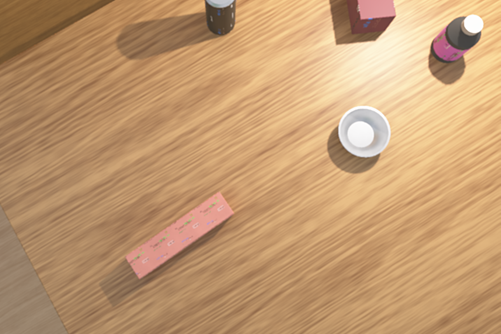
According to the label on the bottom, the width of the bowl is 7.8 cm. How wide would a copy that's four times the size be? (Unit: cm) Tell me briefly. That would be 31.2 cm.
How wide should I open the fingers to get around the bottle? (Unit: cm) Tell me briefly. Measured across, the bottle comes to 4.8 cm.
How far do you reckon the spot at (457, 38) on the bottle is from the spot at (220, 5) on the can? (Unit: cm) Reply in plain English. Straight-line distance, the spot at (457, 38) on the bottle to the spot at (220, 5) on the can: 35.7 cm.
